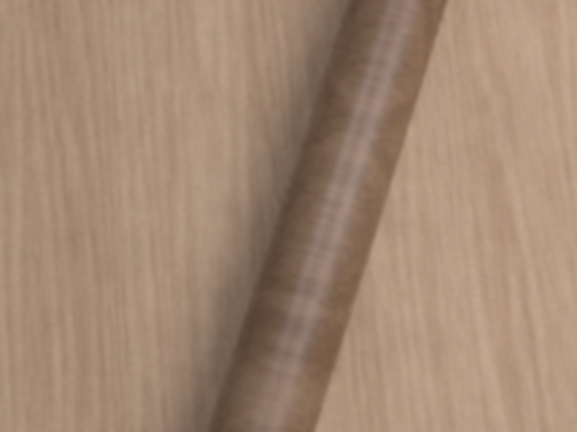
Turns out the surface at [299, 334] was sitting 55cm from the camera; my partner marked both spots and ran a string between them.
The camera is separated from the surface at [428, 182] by 60.3cm.
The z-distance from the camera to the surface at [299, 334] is 55cm.
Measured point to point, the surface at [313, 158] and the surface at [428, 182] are 4.9cm apart.
